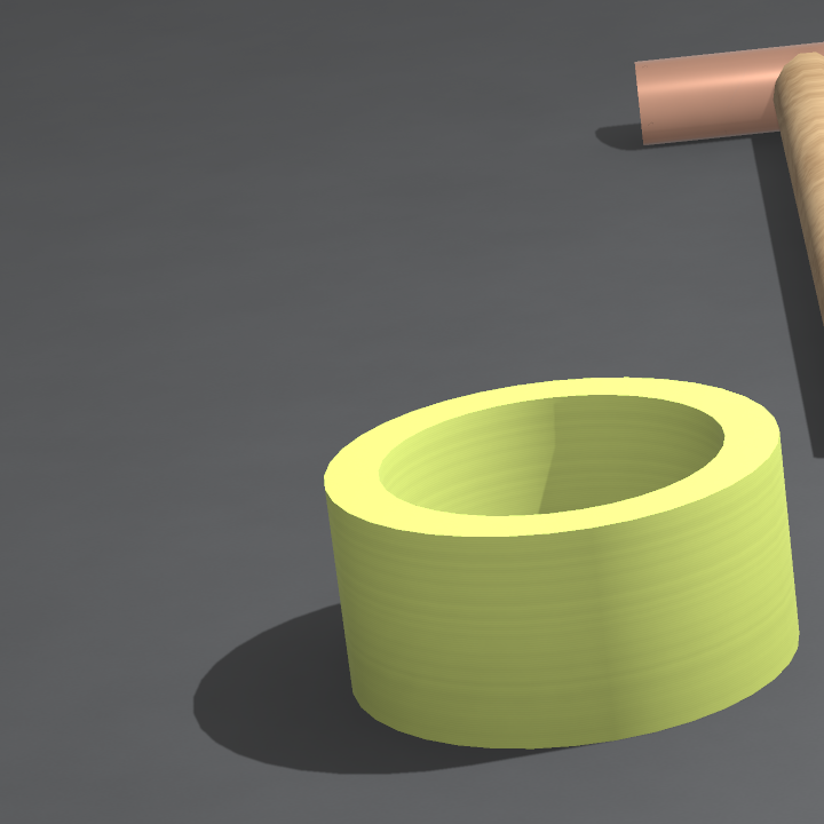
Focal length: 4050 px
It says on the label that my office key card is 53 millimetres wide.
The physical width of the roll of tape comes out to 98 millimetres.
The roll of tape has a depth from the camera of 840 millimetres.
